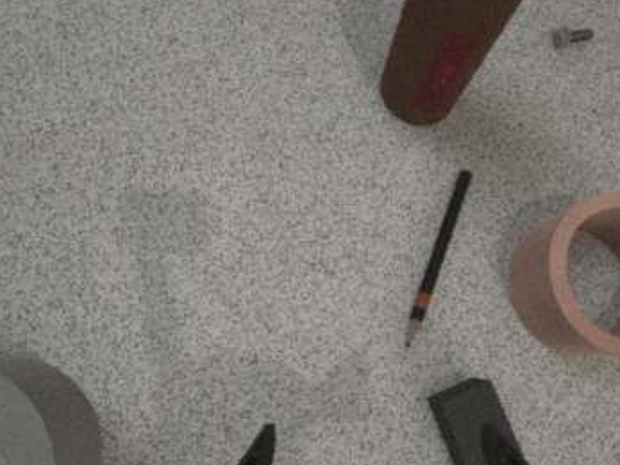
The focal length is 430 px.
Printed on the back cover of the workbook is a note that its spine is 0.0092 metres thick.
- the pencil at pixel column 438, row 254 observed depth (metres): 0.264
